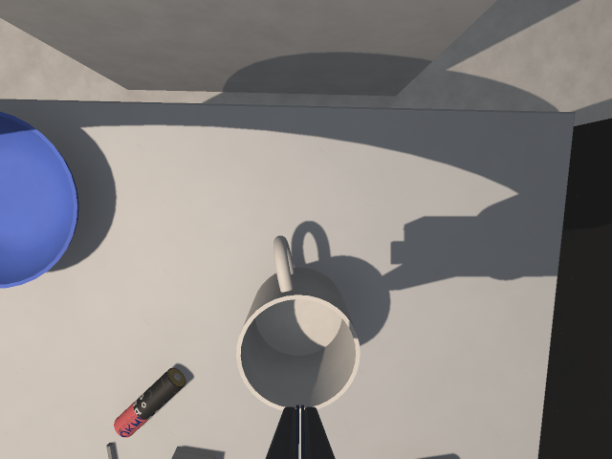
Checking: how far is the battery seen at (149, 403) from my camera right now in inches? approximately 12.3 inches
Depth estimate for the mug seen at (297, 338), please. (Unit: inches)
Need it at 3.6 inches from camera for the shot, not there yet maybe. approximately 12.8 inches
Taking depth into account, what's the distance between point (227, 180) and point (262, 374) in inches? approximately 6.5 inches
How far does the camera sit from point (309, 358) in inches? approximately 12.6 inches
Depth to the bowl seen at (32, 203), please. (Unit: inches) approximately 12 inches
